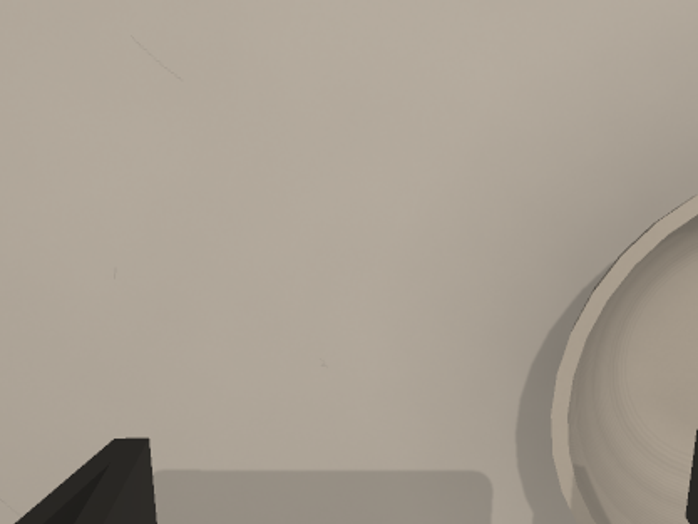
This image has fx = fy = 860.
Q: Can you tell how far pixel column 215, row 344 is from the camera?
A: 7 in
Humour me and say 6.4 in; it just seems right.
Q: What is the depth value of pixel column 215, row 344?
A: 7 in
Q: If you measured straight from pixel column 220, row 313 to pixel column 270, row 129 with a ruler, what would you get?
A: 1.5 in
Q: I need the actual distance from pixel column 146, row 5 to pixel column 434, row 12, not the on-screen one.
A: 2.1 in
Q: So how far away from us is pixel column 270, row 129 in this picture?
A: 6.6 in
